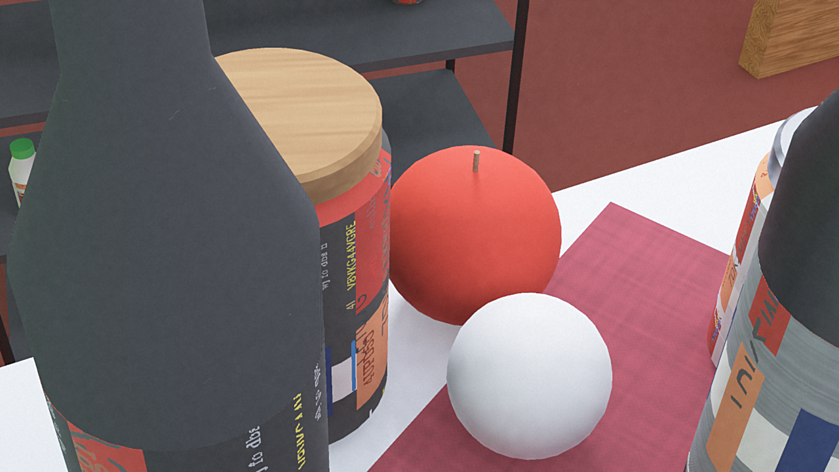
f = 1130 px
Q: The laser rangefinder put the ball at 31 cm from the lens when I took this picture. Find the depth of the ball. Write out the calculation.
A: Distance = 31.0 cm (from the question)
No estimate is needed, so the answer is 31.0 cm.
